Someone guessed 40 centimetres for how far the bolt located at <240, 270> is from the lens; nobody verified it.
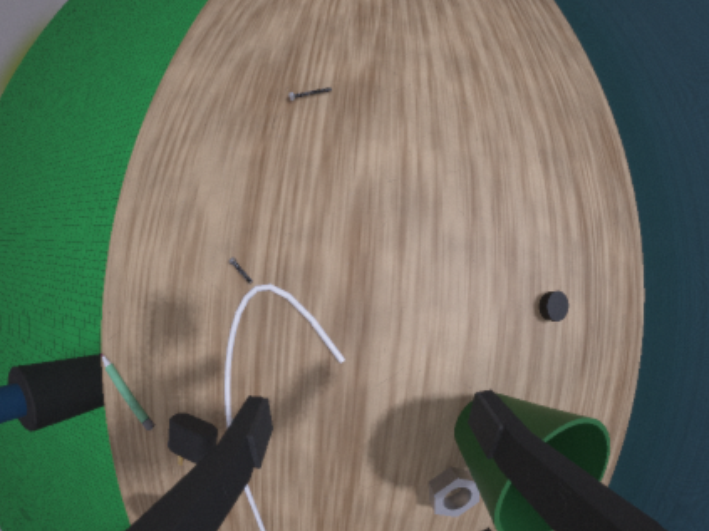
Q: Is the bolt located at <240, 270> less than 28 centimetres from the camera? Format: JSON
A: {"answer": true}
